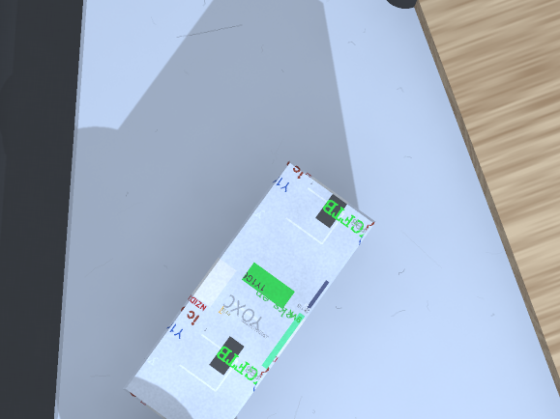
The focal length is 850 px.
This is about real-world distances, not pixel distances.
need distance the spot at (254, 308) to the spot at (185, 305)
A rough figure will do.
0.02m.
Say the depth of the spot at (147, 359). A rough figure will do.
0.26m.
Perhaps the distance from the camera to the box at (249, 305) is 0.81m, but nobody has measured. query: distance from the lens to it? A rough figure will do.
0.26m.
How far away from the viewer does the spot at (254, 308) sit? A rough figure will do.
0.26m.
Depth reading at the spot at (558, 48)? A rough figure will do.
0.32m.
